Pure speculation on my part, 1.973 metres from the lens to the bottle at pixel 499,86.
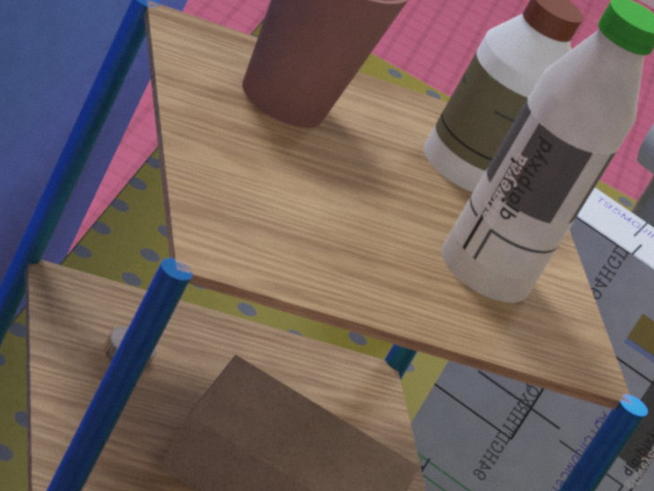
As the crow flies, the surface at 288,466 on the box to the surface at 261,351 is 0.165 metres.
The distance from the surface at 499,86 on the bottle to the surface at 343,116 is 0.092 metres.
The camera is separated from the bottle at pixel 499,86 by 1.161 metres.
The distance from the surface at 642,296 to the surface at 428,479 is 0.226 metres.
